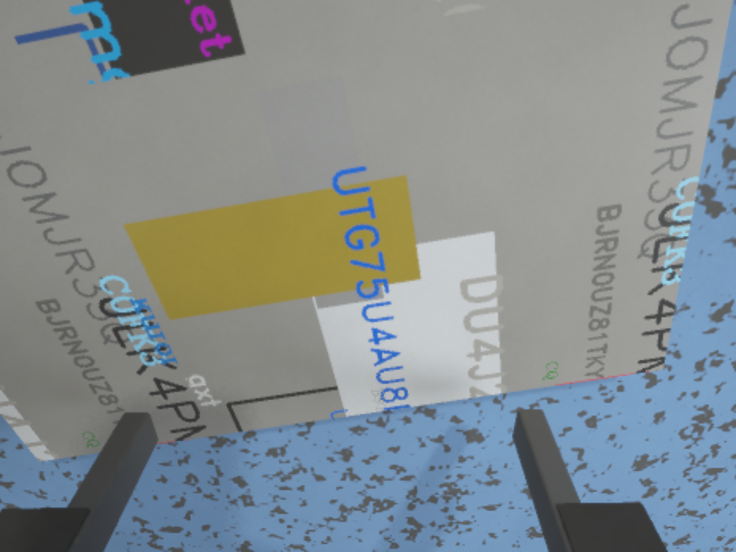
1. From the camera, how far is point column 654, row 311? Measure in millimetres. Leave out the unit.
118
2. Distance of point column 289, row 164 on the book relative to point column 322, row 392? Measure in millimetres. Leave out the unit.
60
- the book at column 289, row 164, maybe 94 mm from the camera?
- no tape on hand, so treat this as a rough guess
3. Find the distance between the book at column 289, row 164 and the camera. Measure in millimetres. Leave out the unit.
100
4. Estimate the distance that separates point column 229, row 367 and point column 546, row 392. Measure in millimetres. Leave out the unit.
92
